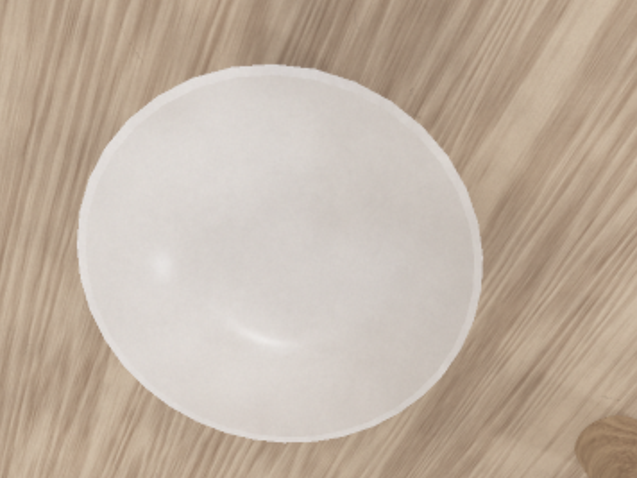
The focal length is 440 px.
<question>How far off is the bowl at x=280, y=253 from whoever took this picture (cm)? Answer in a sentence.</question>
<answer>In camera coordinates, the bowl at x=280, y=253 has a depth of 19.1 centimeters.</answer>
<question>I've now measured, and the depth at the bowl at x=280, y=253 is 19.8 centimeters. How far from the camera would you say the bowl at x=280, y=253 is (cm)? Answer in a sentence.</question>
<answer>Along the camera's viewing axis, the bowl at x=280, y=253 is 19.8 centimeters out.</answer>
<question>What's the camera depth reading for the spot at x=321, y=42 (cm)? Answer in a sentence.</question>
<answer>The distance between the lens and the spot at x=321, y=42 is 17.5 centimeters.</answer>
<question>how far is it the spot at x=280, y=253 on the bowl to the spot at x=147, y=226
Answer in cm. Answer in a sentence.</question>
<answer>Between the spot at x=280, y=253 on the bowl and the spot at x=147, y=226, the distance is 5.5 centimeters.</answer>
